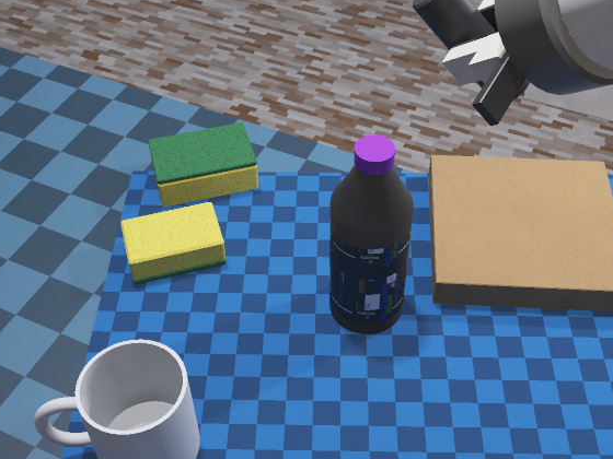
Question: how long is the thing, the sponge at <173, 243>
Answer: ~8.5 cm.

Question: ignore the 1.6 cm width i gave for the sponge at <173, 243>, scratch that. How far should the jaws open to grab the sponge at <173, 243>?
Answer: ~6.1 cm.

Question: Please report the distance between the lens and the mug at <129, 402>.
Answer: ~67.3 cm.

